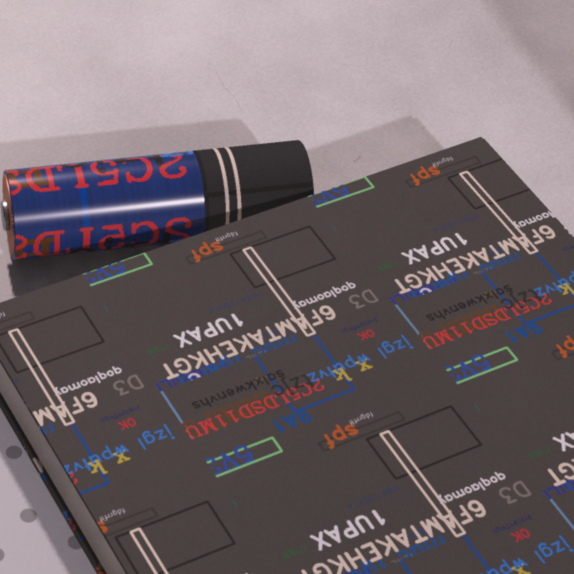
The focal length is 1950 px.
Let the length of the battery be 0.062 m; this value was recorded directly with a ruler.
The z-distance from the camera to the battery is 0.382 m.
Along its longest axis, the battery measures 0.062 m.
